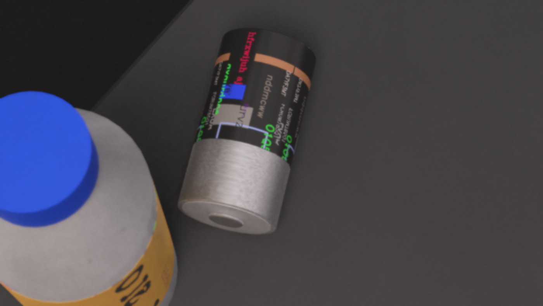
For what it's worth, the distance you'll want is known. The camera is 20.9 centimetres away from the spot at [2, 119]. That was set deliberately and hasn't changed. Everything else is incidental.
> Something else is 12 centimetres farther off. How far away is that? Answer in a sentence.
That comes to 32.9 centimetres.
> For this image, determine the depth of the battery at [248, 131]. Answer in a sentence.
The distance from the camera to the battery at [248, 131] is 28.1 centimetres.
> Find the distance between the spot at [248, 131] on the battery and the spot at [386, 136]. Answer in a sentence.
As the crow flies, the spot at [248, 131] on the battery to the spot at [386, 136] is 4.4 centimetres.
